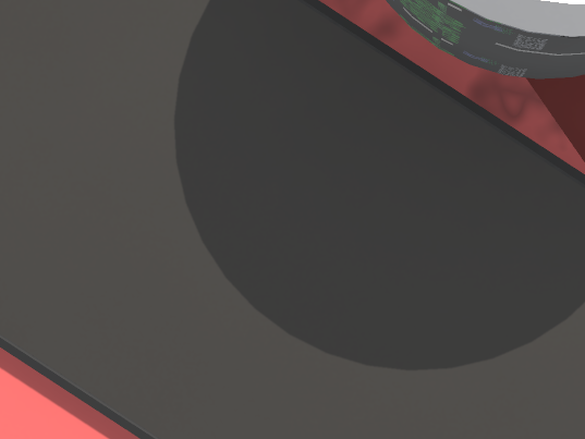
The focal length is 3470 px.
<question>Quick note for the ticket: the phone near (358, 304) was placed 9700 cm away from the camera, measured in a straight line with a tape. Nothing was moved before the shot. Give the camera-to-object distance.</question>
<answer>It looks closer to 57.3 cm, so I'd double-check that 9700 cm.</answer>
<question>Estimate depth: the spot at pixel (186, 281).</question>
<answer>Around 57.4 cm</answer>
